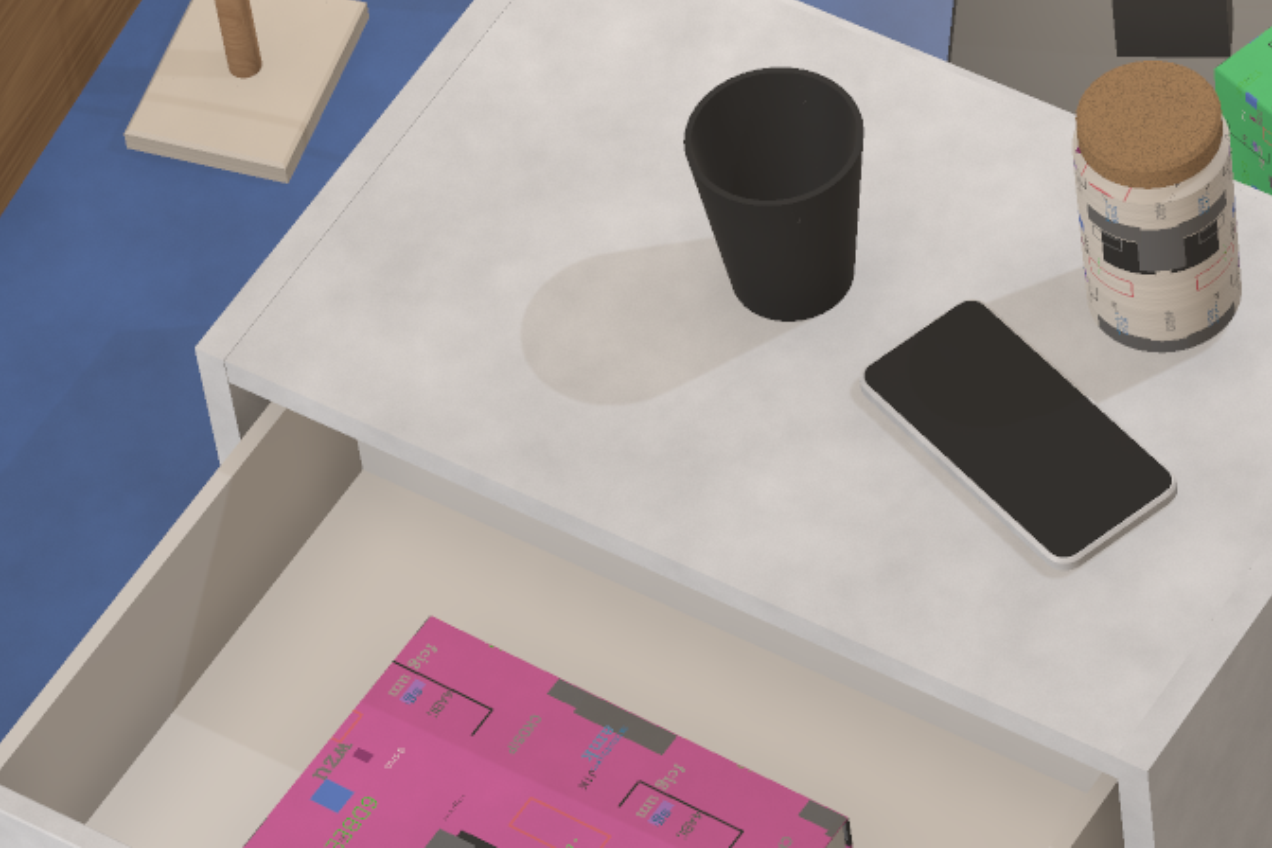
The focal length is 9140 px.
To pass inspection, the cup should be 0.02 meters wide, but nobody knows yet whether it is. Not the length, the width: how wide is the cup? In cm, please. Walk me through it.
Depth ≈ 392.1 cm
Opposite edges: (699, 194), (858, 194)
Size in pixels = 858 − 699 = 159 px
True size = depth × size in pixels ÷ focal length = 392.1 × 159 ÷ 9140 = 6.8 cm
